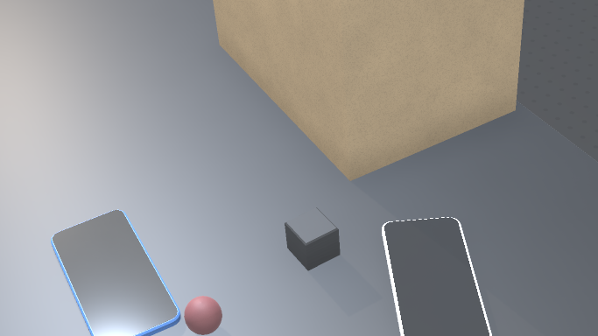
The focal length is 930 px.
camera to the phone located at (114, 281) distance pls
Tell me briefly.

Roughly 842 mm from the viewpoint.

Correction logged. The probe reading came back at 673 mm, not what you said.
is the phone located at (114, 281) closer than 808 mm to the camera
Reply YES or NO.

YES.

